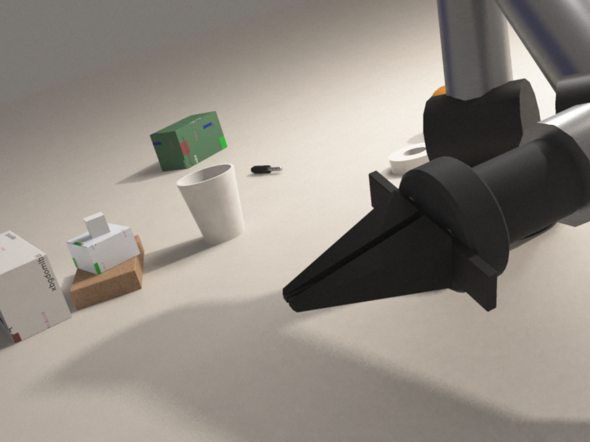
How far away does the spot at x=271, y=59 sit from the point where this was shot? 2836 millimetres
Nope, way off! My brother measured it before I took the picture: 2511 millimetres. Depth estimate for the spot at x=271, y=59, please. 2511 millimetres
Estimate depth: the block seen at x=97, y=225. 827 millimetres
